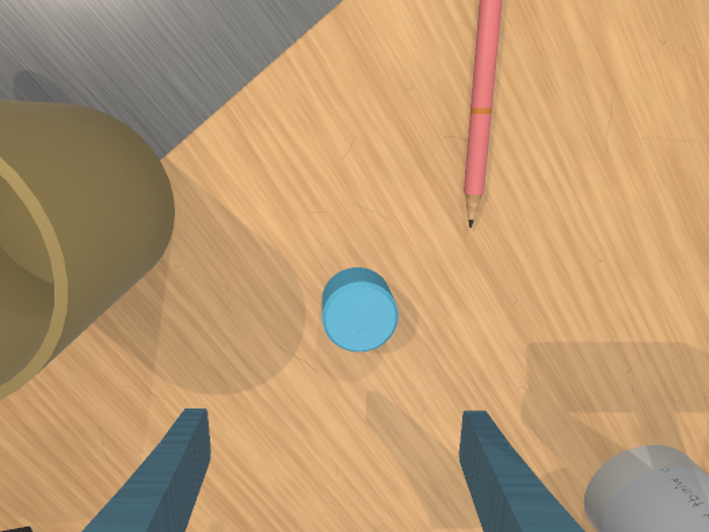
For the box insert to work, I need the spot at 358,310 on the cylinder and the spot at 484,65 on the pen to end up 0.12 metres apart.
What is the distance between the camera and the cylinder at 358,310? 0.176 metres
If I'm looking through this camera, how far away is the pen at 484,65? 0.163 metres
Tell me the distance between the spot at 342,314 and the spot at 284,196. 0.053 metres
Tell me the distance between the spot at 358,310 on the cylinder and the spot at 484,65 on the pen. 0.101 metres
